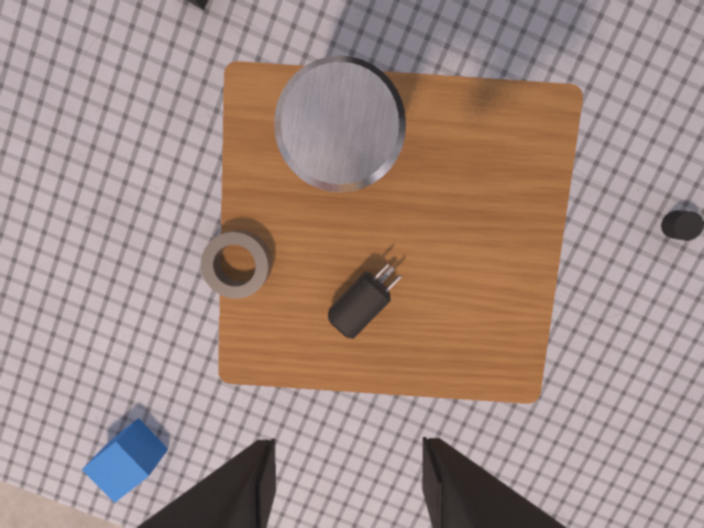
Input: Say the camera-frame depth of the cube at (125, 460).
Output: Approx. 35 centimetres.
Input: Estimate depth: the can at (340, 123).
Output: Approx. 22.5 centimetres.
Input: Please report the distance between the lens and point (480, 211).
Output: Approx. 35.2 centimetres.
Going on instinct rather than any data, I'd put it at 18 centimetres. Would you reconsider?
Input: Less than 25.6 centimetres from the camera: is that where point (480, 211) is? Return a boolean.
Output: False
